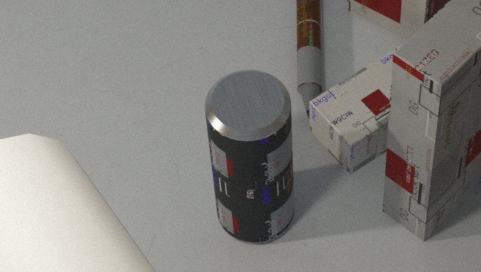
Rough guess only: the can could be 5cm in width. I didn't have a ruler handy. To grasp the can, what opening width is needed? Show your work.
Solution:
Depth ~ 92.7 cm
Endpoints: (210, 157), (292, 155)
Size in the image = sqrt((292 - 210)**2 + (157 - 155)**2) = 82 px
Focal length ~ 1460 px
True size = depth * size in the image / focal length = 92.7 * 82 / 1460 = 5.2 cm
